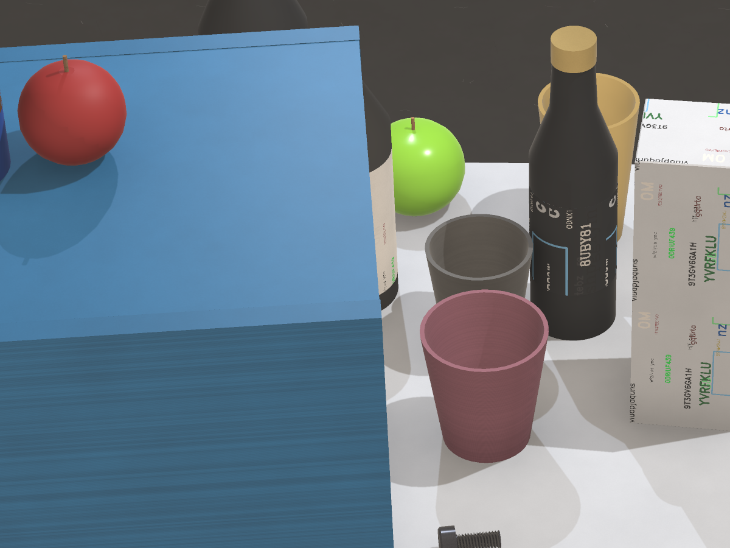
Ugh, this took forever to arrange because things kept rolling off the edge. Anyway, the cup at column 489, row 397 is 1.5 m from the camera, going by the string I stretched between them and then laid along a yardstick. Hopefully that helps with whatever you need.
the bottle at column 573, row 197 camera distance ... 1.6 m
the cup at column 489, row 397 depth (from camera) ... 1.5 m
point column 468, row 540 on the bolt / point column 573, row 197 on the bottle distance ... 0.2 m
